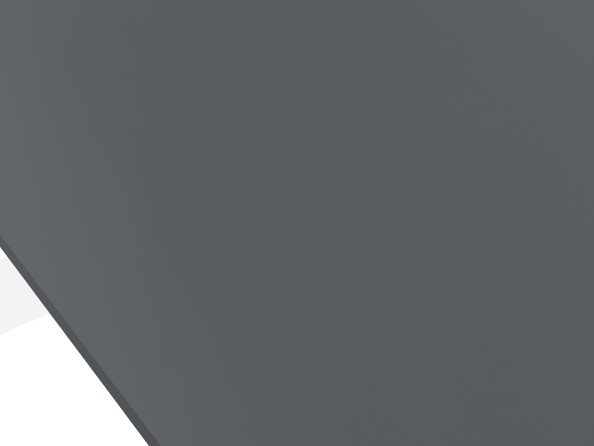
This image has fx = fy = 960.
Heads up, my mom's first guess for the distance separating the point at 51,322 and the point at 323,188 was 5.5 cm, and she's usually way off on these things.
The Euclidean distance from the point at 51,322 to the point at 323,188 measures 42.5 cm.
